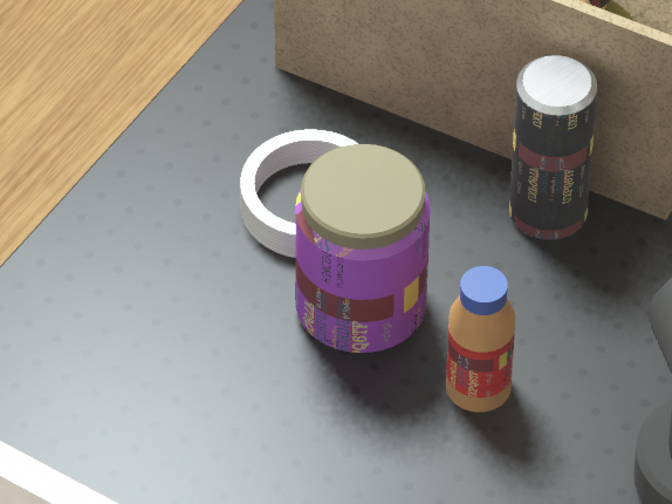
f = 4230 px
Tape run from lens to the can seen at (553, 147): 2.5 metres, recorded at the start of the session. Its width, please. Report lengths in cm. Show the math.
Distance from the camera = 250.0 cm (given)
Opposite edges: (513, 145), (592, 150)
Apparent size = √((592 − 513)² + (150 − 145)²) = 79 px
Actual size = distance from the camera × apparent size ÷ focal length = 250.0 × 79 ÷ 4230 = 4.7 cm
